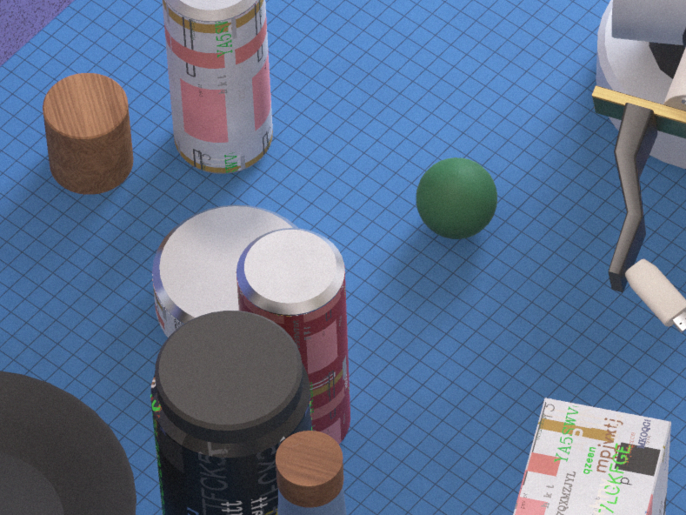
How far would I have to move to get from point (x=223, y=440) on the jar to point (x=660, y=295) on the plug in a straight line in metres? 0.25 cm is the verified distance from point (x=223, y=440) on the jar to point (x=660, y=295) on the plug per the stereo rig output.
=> I think there's been a mix-up: it looks like 0.25 m, not 0.25 cm.
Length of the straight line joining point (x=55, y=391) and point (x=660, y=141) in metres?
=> 0.35 m
